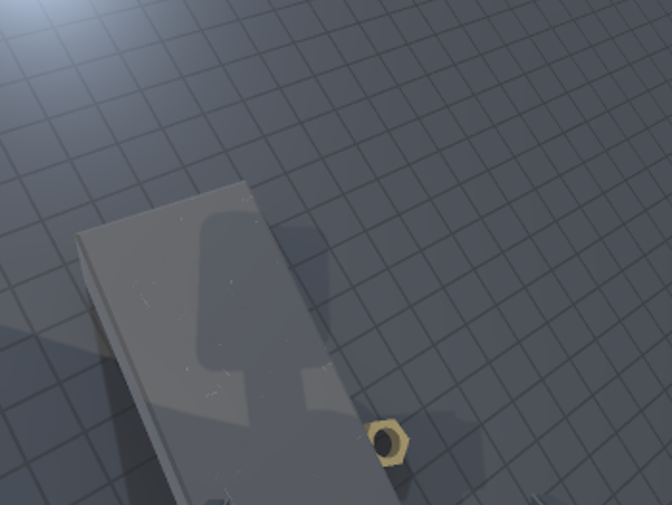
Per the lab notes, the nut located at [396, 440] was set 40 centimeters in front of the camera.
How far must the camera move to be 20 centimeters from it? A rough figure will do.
20 centimeters.

